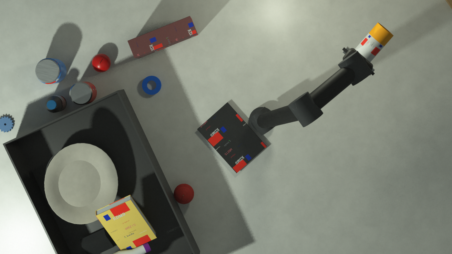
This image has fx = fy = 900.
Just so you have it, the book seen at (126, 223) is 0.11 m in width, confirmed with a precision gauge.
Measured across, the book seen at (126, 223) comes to 0.11 m.
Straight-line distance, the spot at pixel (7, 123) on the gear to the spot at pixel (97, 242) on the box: 0.42 m.
